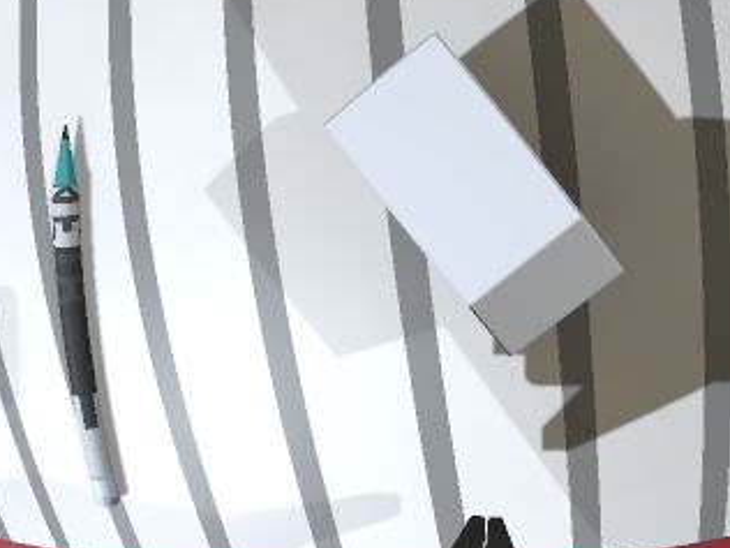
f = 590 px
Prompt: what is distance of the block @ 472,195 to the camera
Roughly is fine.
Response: 0.11 metres

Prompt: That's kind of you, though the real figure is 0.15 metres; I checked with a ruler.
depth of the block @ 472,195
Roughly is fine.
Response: 0.15 metres

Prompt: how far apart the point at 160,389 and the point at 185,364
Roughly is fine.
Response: 0.02 metres

